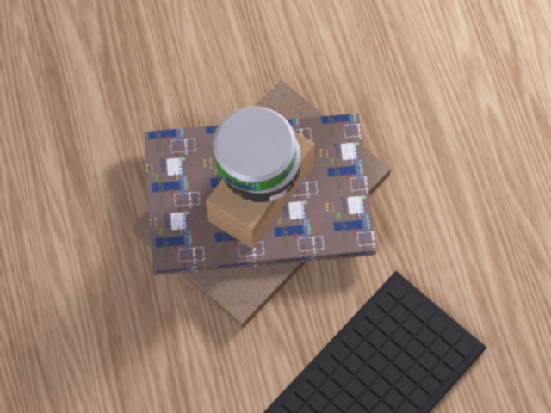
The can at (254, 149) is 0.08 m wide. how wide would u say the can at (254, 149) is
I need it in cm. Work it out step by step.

Real span ≈ 8.0 cm (from the question)
No estimate is needed, so the answer is 8.0 cm.
